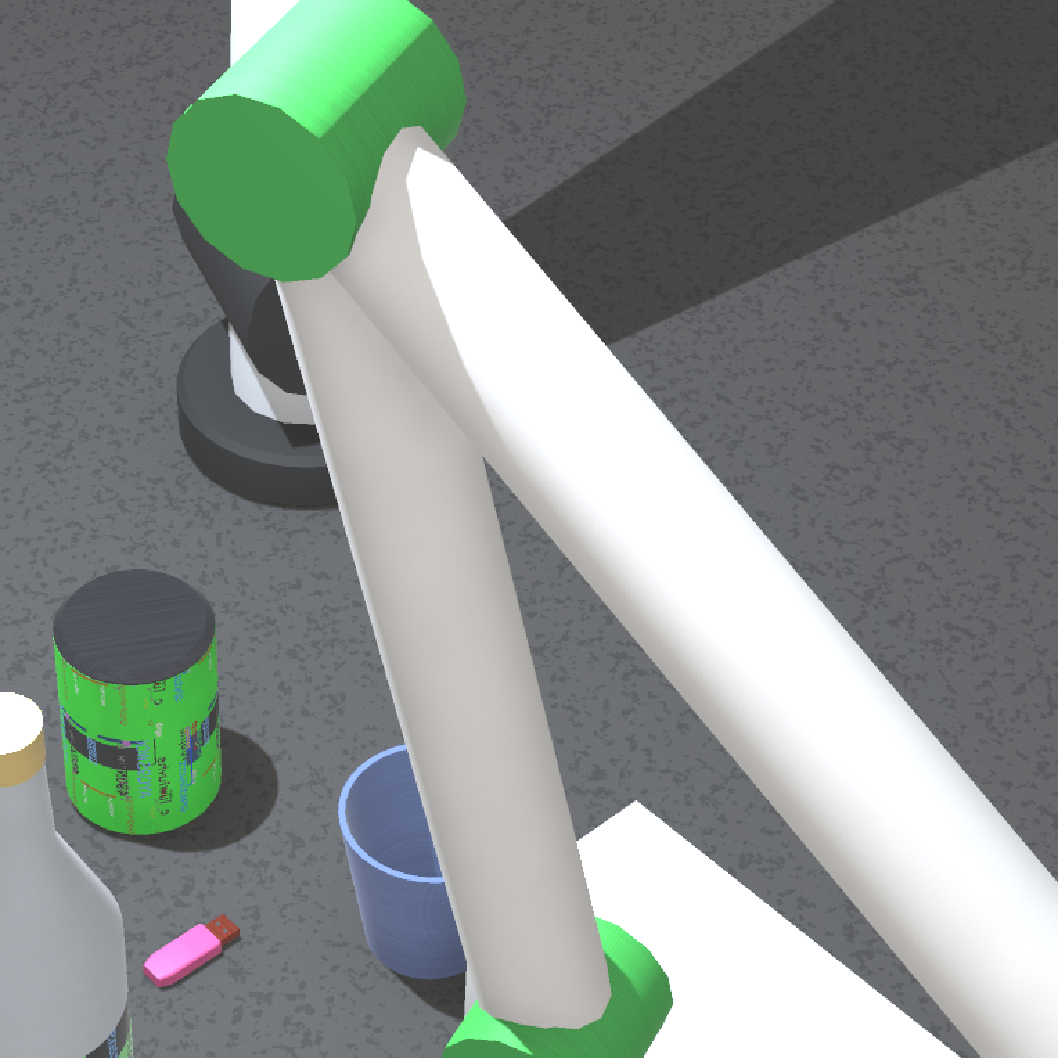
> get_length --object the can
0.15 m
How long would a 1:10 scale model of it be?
0.015 m
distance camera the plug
approx. 1.628 m
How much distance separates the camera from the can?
approx. 1.621 m
